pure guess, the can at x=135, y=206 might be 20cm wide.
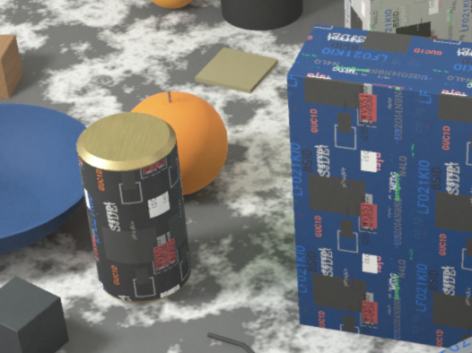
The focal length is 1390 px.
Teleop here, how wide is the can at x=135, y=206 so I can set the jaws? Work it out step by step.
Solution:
Depth ~ 93.9 cm
Edges: (88, 215), (183, 199)
Size in the image = sqrt((183 - 88)**2 + (215 - 199)**2) = 96 px
Physical size = depth * size in the image / focal length = 93.9 * 96 / 1390 = 6.5 cm
